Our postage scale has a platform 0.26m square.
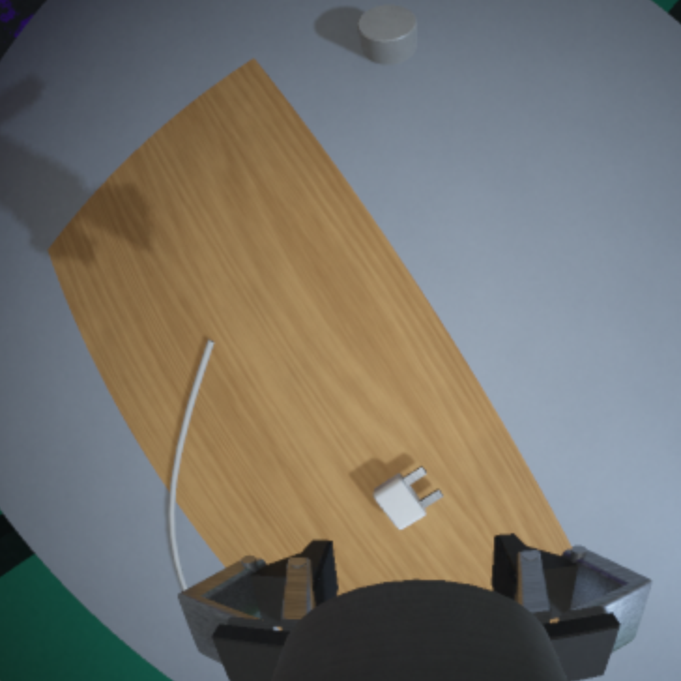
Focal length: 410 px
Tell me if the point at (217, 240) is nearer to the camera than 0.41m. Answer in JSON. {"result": true}
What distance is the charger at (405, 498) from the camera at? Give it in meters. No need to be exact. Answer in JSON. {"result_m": 0.27}
